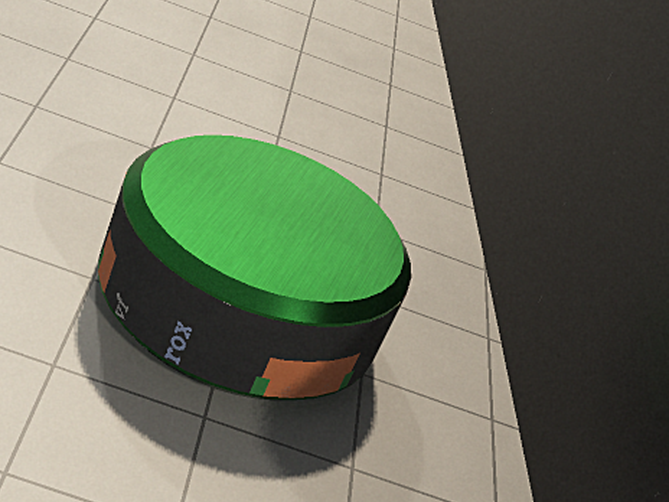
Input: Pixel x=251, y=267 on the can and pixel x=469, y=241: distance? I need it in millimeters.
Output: about 145 millimetres
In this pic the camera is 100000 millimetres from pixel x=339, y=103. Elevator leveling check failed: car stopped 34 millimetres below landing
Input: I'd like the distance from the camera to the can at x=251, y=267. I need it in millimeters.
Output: about 320 millimetres
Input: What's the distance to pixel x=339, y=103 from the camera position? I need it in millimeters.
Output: That 100000 millimetres doesn't fit this picture. I'd estimate 501 millimetres.
